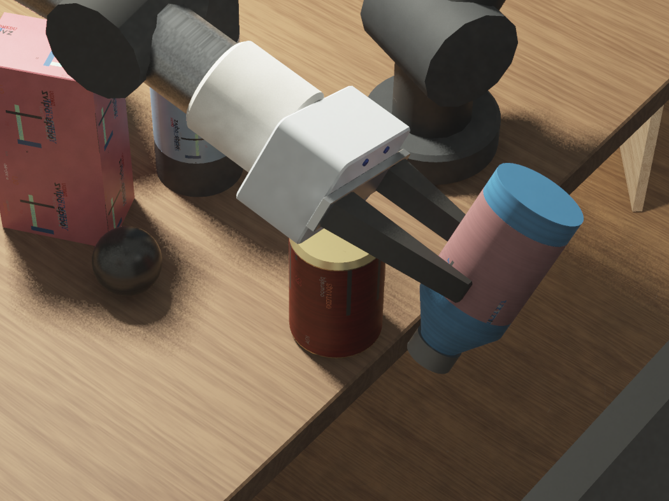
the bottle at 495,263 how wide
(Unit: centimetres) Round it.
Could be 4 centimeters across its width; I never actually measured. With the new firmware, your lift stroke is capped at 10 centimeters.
6 centimeters.
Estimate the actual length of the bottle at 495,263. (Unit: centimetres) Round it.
13 centimeters.
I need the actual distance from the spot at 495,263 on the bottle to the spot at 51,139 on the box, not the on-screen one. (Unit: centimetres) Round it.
51 centimeters.
